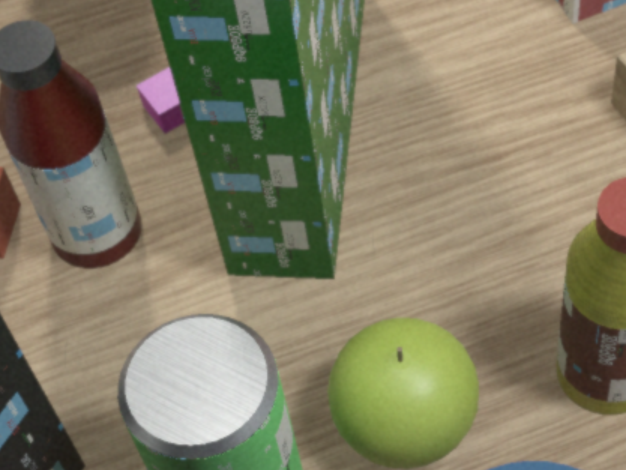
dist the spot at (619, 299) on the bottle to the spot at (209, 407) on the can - 0.178 m
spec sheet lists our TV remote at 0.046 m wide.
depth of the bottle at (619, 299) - 0.614 m
